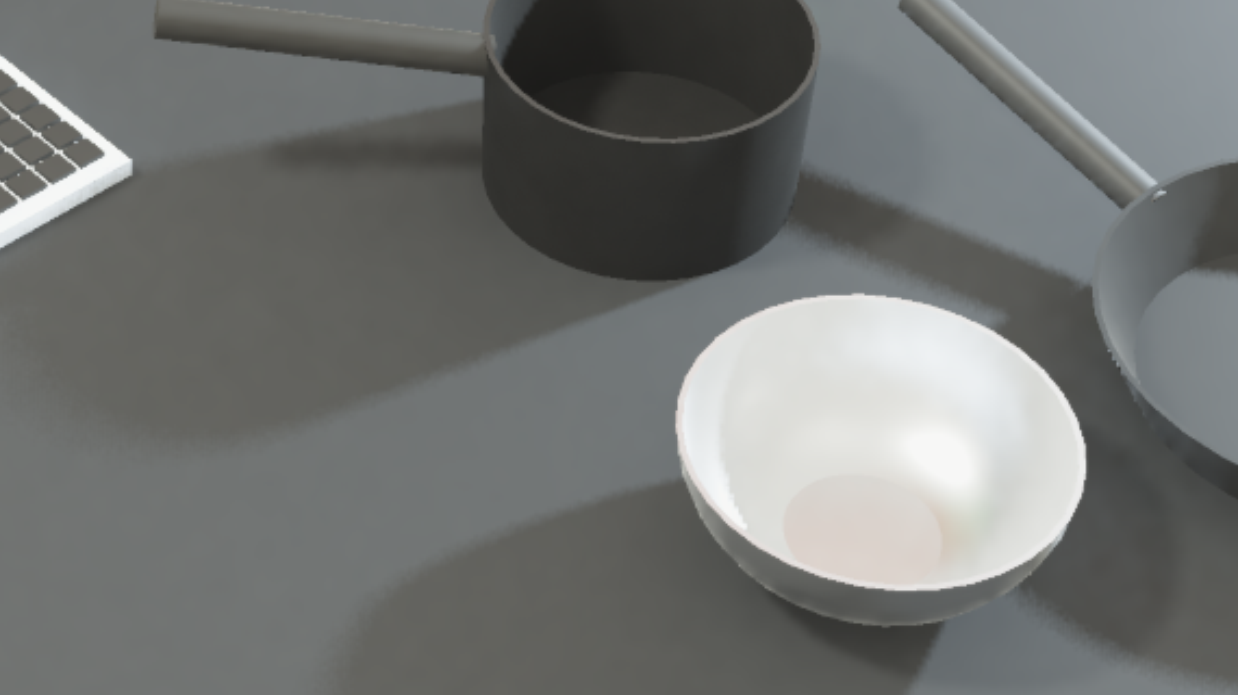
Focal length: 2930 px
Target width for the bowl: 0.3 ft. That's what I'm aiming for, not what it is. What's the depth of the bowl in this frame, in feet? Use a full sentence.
The distance from the camera to the bowl is 4.5 ft.

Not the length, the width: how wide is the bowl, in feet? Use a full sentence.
Width-wise, the bowl comes in at 0.6 ft.

